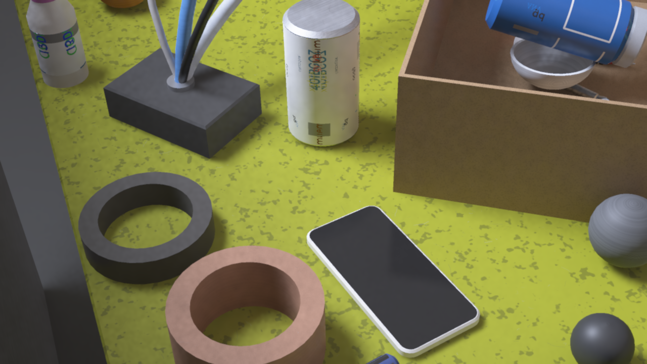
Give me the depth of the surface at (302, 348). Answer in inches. 22.7 inches.
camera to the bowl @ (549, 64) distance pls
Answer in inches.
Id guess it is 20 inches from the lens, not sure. 34.3 inches.
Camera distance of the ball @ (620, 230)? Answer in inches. 25.6 inches.
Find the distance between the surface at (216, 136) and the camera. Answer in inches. 31 inches.
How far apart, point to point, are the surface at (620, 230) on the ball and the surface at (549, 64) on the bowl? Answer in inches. 10.5 inches.
